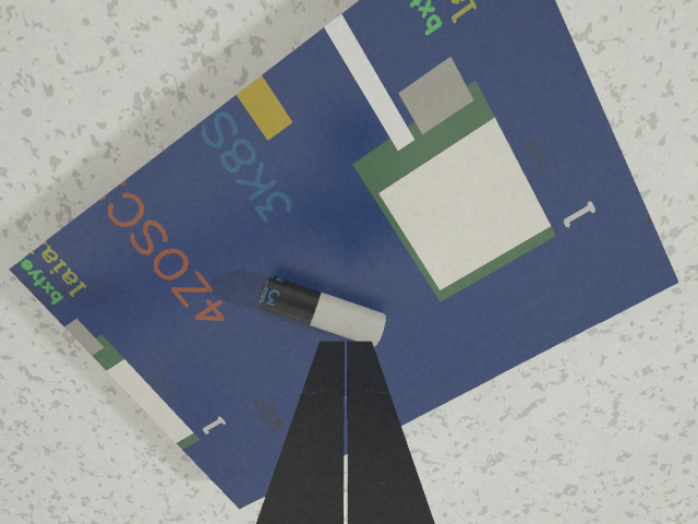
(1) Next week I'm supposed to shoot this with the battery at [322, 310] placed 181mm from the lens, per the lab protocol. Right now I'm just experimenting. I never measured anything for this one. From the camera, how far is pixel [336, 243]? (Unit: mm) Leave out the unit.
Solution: 158
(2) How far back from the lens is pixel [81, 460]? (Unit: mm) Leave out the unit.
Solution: 220
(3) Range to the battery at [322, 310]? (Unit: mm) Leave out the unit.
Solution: 152
